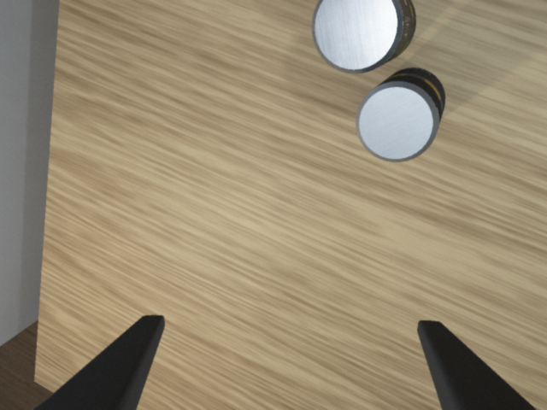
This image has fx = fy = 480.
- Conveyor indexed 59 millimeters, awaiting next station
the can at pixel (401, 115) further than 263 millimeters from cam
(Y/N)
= Y
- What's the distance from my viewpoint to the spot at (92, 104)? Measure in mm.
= 636
